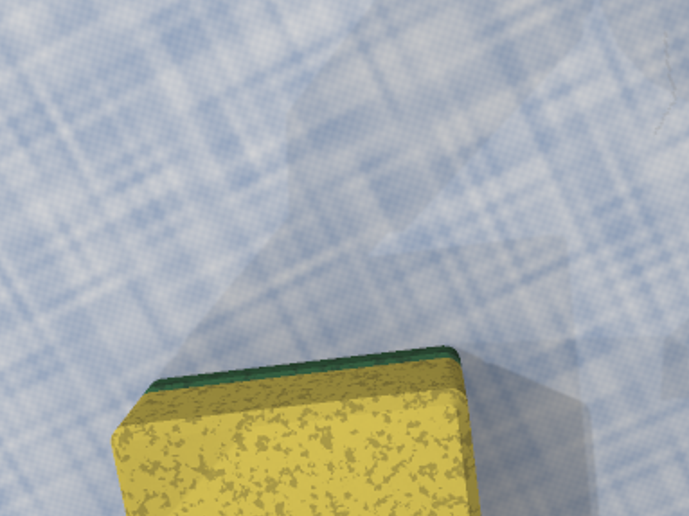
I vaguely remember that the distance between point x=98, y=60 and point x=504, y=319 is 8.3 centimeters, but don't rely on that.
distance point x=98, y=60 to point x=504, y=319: 8.7 centimeters.
